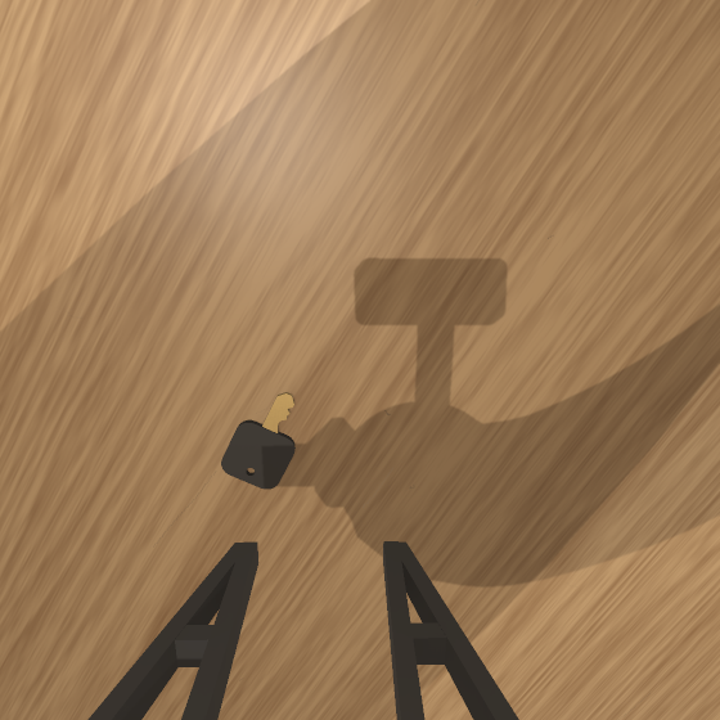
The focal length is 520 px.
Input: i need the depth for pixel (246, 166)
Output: 0.199 meters
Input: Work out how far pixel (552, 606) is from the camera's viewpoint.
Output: 0.263 meters
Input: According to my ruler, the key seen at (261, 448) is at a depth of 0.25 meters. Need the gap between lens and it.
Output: 0.25 meters
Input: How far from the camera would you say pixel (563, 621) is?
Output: 0.291 meters
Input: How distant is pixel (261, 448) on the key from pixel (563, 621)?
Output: 0.196 meters
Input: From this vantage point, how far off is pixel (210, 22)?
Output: 0.202 meters
